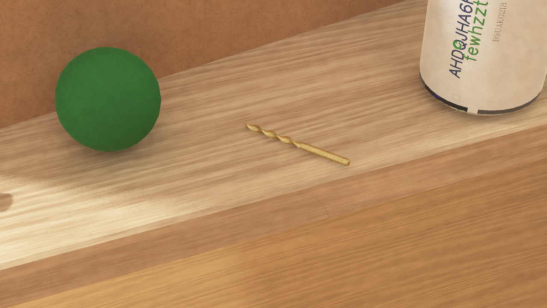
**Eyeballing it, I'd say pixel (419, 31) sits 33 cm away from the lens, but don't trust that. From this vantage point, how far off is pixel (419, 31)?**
The distance from the camera to pixel (419, 31) is 43.2 cm.

